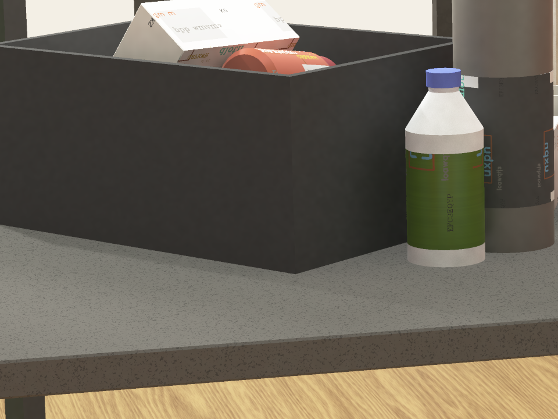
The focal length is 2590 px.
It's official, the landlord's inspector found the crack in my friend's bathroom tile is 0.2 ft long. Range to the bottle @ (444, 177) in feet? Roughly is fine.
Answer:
7
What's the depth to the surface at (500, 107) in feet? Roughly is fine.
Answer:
7
